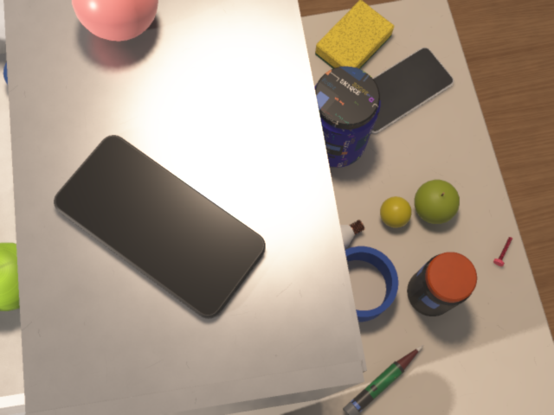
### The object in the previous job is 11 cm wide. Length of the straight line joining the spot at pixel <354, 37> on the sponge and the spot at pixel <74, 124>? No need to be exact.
Just about 58 cm.

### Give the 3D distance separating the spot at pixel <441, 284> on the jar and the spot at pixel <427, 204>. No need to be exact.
About 14 cm, straight-line.

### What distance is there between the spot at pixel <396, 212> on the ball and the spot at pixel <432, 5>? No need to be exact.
They're about 35 cm apart.

